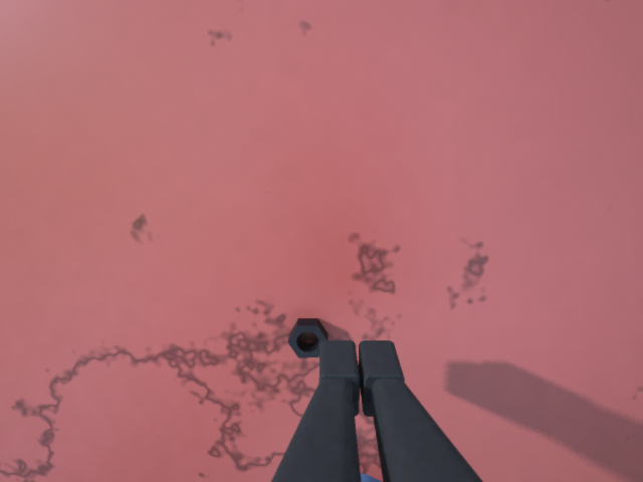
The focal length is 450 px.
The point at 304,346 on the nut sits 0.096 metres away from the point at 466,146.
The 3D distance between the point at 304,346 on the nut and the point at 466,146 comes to 0.096 metres.
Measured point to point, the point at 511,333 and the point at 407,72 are 0.107 metres apart.
